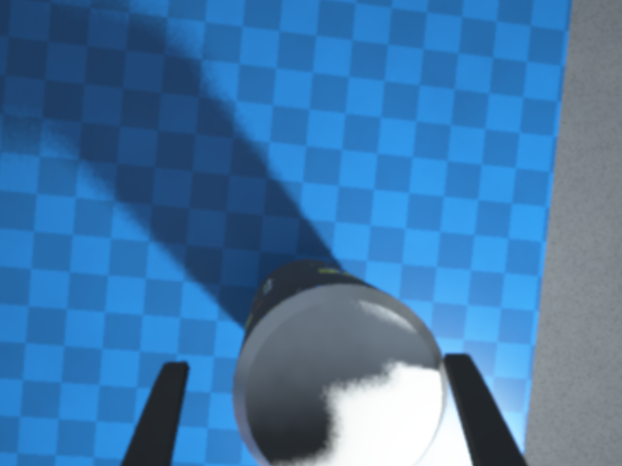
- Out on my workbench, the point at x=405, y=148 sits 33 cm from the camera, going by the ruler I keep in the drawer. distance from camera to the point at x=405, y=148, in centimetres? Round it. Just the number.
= 33
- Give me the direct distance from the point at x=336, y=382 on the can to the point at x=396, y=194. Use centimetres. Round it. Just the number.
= 20
